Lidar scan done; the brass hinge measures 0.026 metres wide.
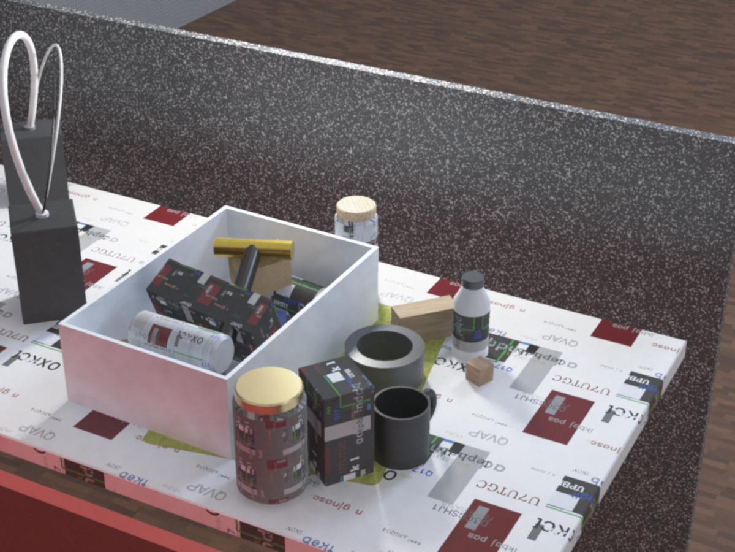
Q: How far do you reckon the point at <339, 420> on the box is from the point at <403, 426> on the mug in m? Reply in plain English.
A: Going straight from the point at <339, 420> on the box to the point at <403, 426> on the mug covers 0.09 metres.
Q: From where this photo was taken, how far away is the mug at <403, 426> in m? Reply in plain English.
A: The depth of the mug at <403, 426> is 1.68 metres.
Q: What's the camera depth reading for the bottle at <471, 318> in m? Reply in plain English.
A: The distance from the camera to the bottle at <471, 318> is 1.89 metres.
